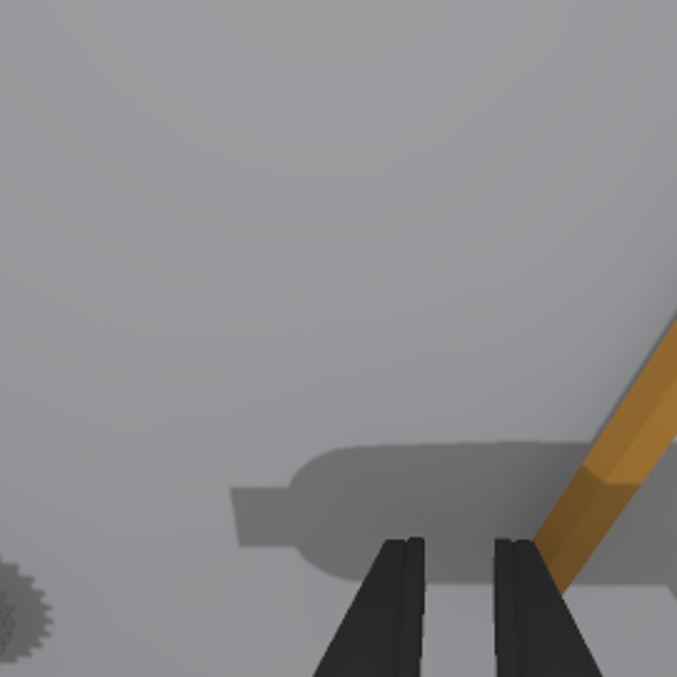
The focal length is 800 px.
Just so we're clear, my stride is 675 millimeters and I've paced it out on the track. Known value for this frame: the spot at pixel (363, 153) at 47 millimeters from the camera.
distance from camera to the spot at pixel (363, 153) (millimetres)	47
